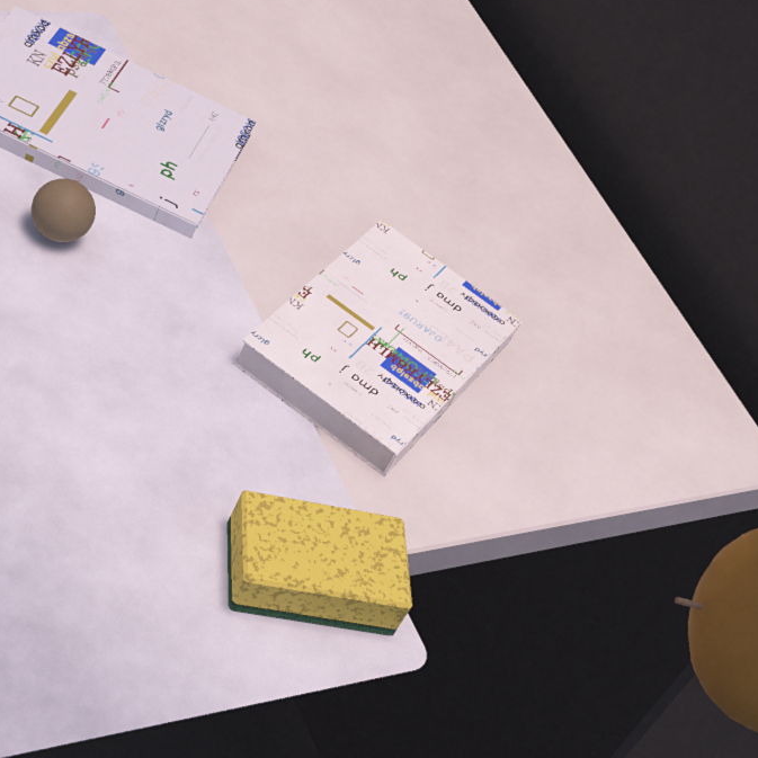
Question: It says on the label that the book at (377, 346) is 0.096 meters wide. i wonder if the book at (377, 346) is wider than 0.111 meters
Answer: No.

